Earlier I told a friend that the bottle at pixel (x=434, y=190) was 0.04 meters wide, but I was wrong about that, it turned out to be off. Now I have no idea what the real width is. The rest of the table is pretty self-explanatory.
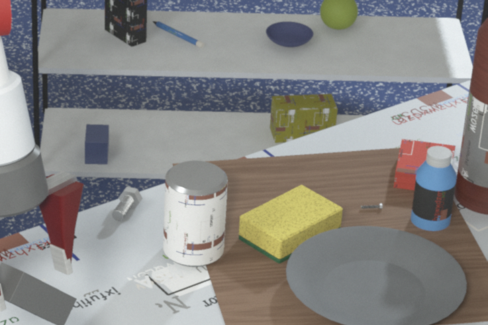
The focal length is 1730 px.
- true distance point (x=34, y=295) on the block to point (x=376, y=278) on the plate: 0.63 meters
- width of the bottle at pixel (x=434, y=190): 0.05 meters
